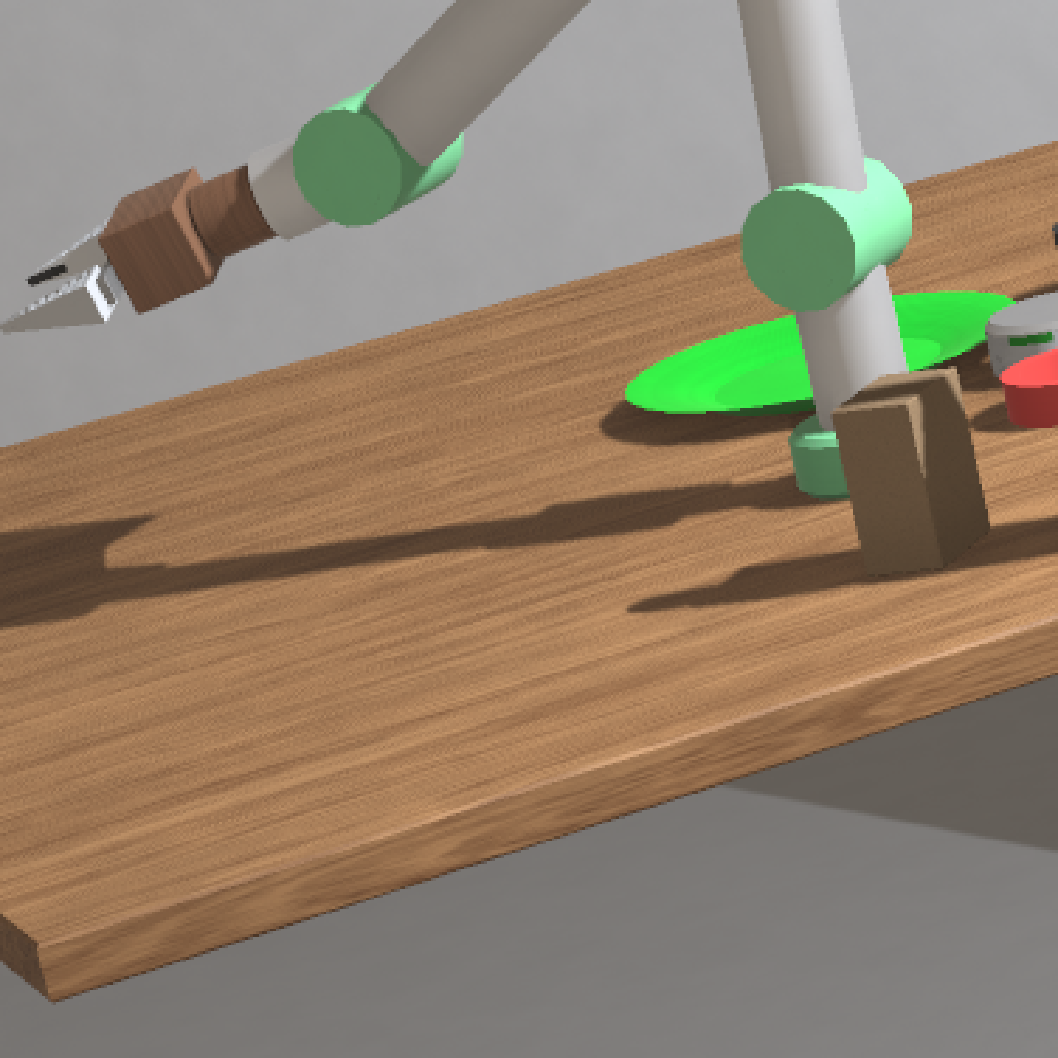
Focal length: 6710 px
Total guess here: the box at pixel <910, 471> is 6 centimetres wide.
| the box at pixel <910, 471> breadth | 7 centimetres |
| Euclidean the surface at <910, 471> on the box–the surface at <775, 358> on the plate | 58 centimetres |
